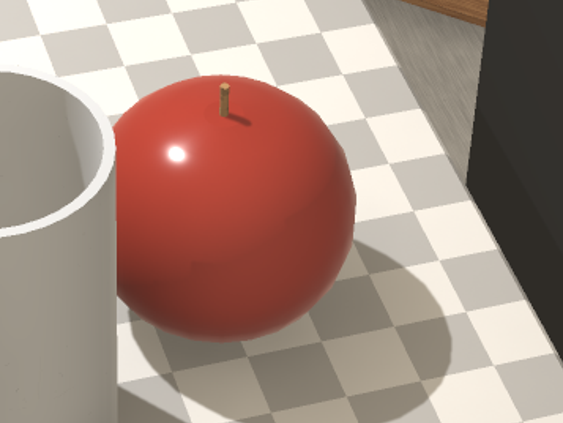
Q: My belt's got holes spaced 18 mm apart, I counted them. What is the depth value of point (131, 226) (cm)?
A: 67.3 centimeters
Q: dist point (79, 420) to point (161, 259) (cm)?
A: 5.1 centimeters
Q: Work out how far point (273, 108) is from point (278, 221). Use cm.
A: 3.6 centimeters
